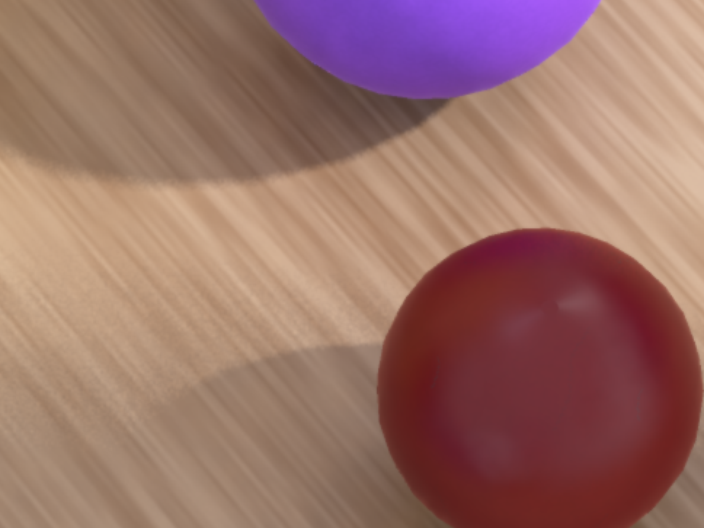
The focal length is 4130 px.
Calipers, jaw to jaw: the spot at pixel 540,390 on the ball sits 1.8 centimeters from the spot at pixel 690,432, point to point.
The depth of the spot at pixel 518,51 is 40.7 centimeters.
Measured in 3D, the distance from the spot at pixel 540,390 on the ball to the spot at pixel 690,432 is 1.8 centimeters.
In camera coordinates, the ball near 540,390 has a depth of 37.7 centimeters.
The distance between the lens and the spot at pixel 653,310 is 38.3 centimeters.
